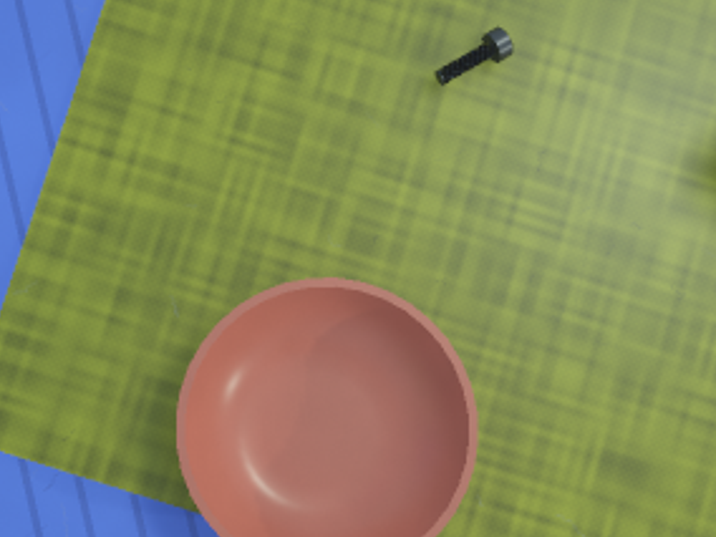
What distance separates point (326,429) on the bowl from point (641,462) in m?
0.112
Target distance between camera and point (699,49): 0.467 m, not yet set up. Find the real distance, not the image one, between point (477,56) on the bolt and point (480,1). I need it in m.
0.025
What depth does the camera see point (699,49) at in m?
0.472
